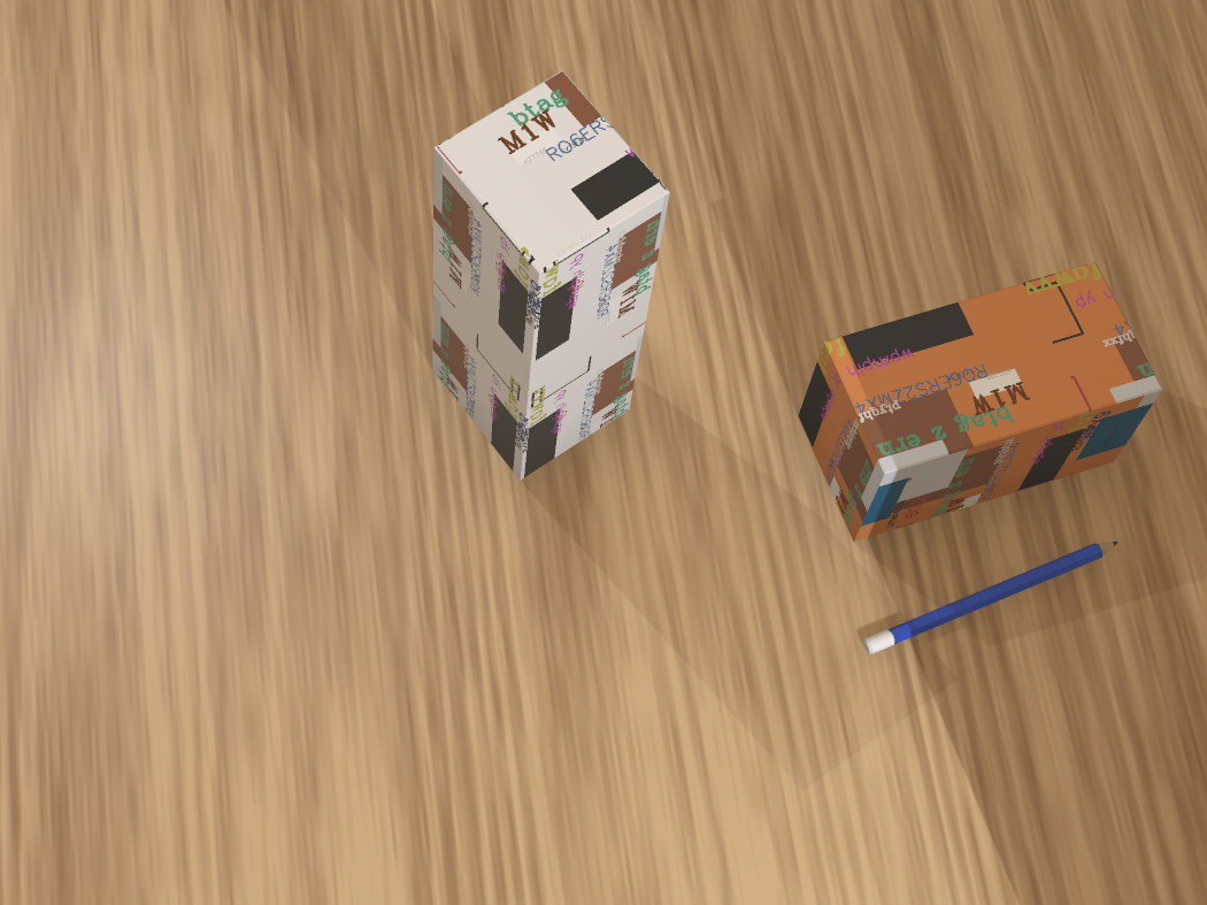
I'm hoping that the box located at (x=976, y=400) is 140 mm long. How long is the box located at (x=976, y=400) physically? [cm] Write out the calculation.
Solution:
Depth ~ 99.6 cm
Endpoints: (813, 449), (1140, 349)
Apparent size = sqrt((1140 - 813)**2 + (449 - 349)**2) = 342 px
Focal length ~ 2190 px
Actual size = depth * apparent size / focal length = 99.6 * 342 / 2190 = 15.6 cm
